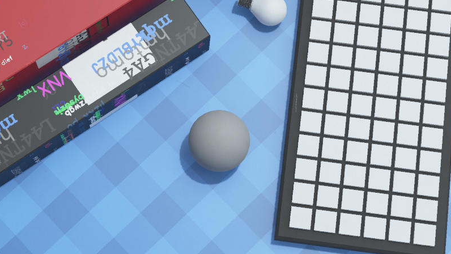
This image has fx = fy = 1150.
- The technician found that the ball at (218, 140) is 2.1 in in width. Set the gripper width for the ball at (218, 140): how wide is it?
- 2.1 in
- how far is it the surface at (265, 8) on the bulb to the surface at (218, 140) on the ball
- 5.5 in
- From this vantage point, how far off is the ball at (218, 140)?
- 38.8 in
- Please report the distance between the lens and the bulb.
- 41.2 in
